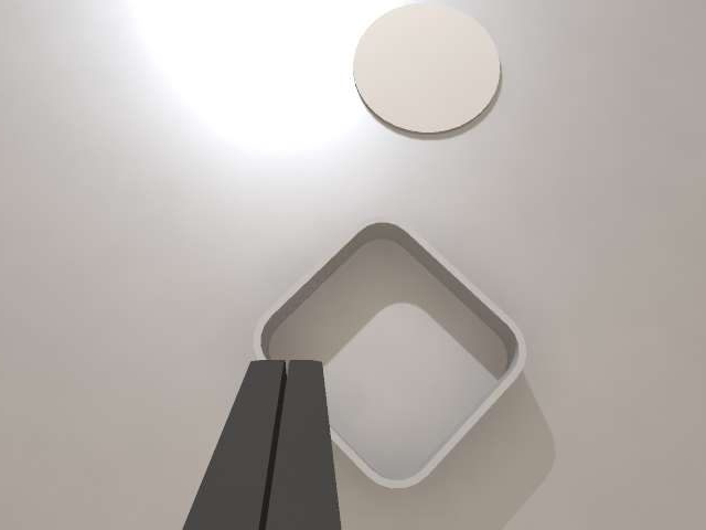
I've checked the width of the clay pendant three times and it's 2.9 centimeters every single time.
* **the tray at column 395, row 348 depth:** 40.3 centimeters
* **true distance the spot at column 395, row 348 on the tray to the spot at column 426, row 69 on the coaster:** 19.8 centimeters
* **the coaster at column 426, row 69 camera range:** 45.4 centimeters
